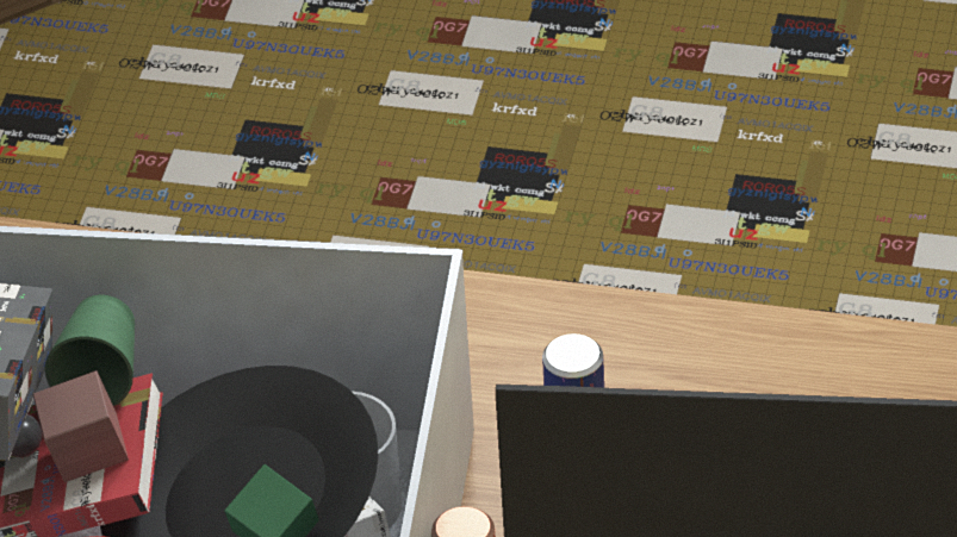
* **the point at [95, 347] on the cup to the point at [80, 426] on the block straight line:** 0.17 metres.
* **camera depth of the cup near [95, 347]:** 3.89 metres.
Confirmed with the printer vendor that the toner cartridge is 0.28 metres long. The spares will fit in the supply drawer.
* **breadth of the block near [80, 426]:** 0.06 metres.
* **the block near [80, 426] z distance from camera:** 3.73 metres.
